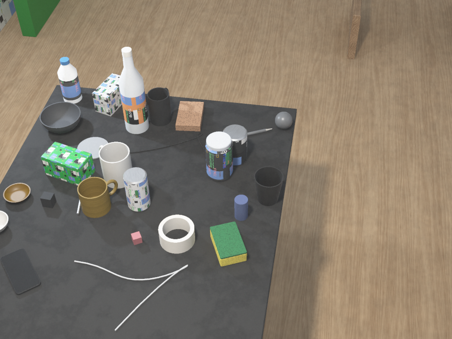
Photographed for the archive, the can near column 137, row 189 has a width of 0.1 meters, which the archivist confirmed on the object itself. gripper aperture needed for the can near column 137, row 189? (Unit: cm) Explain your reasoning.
True span = 10.0 cm (given)
Answer: 10.0 cm
